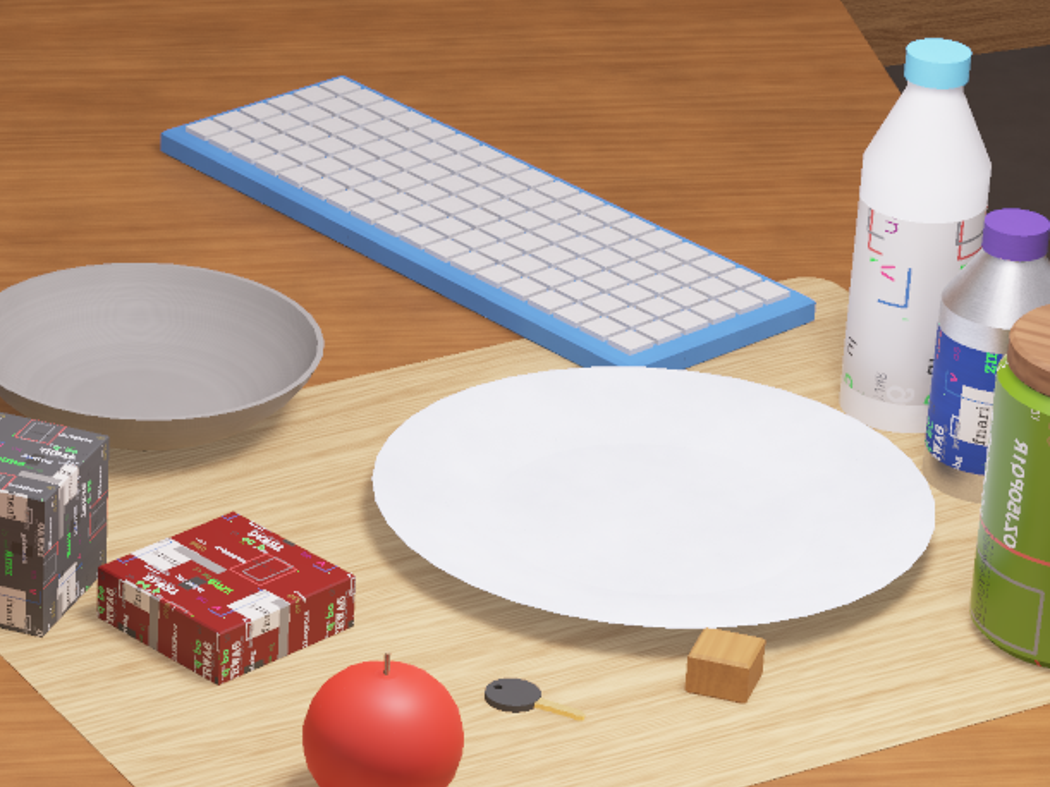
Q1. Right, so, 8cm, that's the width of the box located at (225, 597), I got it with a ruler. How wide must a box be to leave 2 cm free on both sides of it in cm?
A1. That comes to 12 cm.

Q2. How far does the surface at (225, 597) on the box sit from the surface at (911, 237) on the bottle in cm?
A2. It comes to 35 cm.

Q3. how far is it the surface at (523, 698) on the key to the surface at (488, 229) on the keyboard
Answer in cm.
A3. Straight line: 39 cm.

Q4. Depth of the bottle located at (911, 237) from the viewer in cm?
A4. 202 cm from the camera.

